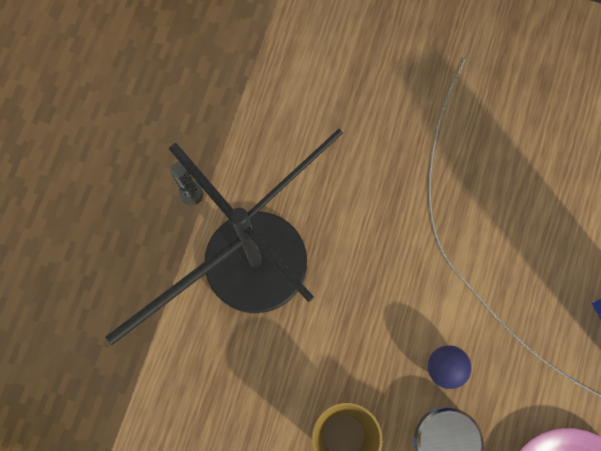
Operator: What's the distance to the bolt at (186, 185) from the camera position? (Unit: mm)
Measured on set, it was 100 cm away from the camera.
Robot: 1000
